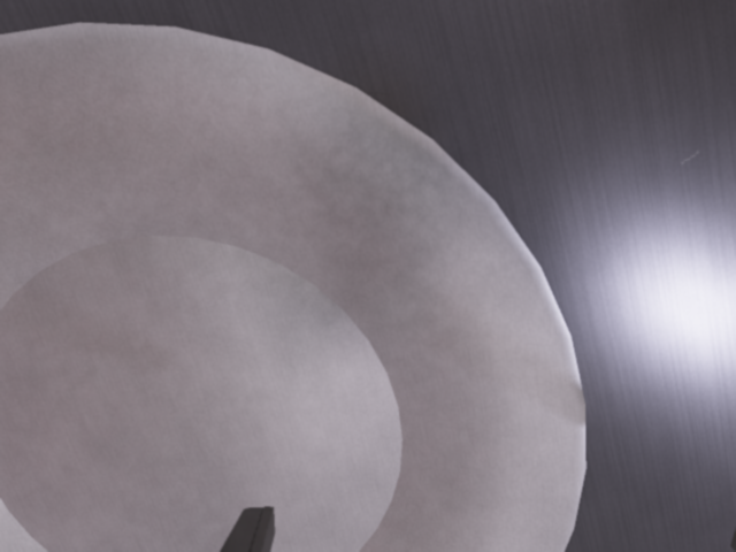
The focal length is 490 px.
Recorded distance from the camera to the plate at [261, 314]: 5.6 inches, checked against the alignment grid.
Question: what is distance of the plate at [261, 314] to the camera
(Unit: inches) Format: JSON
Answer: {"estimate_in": 5.6}

